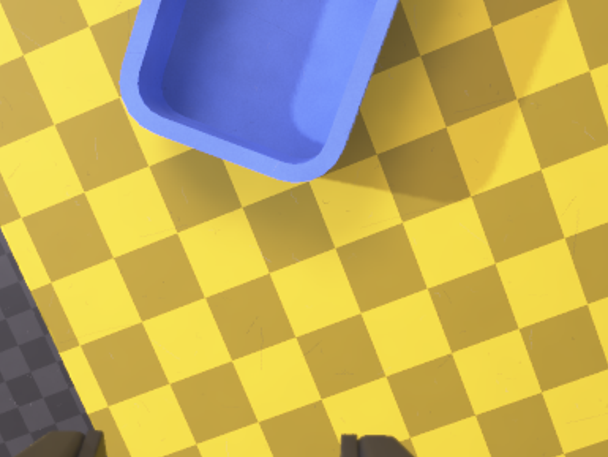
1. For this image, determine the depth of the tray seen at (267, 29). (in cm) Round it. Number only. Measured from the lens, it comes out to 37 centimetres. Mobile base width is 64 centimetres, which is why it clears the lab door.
37
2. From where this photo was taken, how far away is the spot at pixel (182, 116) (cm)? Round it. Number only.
38
